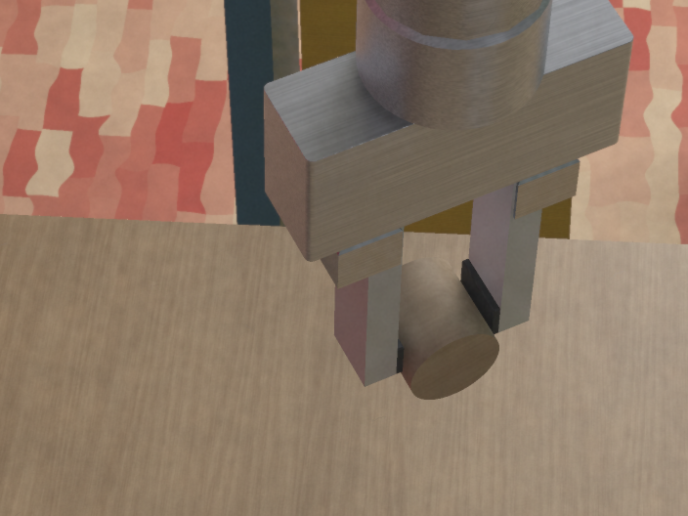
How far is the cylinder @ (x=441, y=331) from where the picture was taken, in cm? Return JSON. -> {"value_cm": 91.3}
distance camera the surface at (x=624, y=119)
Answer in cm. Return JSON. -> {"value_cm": 253.7}
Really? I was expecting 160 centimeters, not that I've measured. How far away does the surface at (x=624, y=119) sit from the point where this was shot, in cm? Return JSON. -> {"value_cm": 253.7}
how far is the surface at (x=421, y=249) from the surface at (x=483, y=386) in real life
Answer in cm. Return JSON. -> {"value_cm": 7.9}
